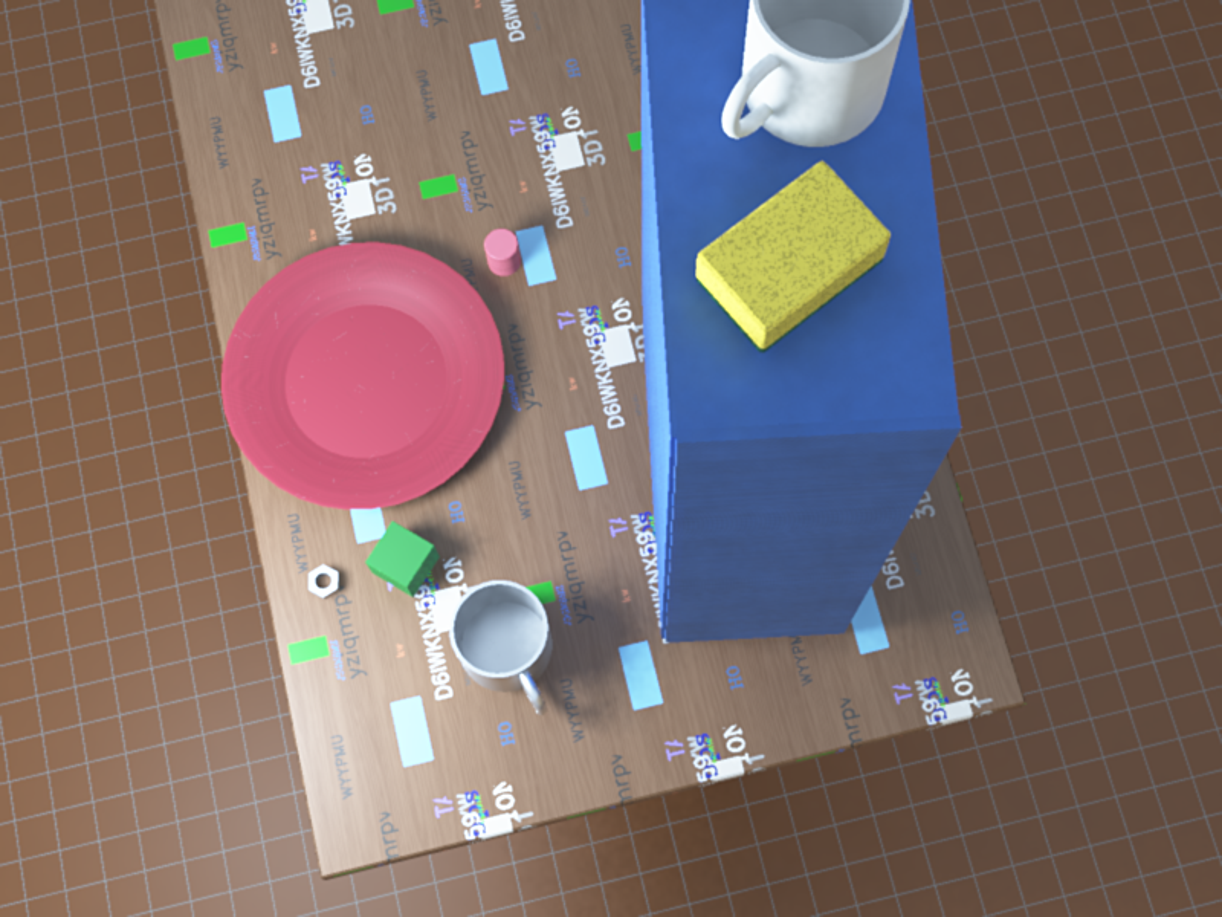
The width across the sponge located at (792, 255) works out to 6.6 cm.
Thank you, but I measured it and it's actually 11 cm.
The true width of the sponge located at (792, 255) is 11 cm.
